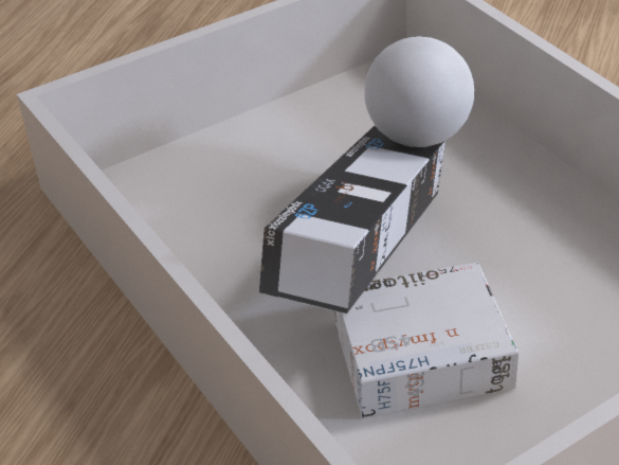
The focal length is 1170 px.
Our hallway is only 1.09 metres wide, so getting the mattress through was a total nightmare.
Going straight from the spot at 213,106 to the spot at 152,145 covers 0.05 metres.
